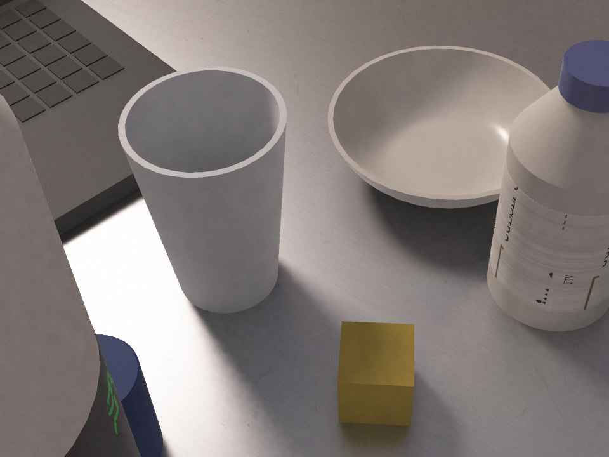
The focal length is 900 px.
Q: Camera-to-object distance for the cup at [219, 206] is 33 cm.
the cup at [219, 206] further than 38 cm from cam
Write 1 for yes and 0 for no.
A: 0
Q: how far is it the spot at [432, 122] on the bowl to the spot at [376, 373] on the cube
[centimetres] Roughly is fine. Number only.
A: 17
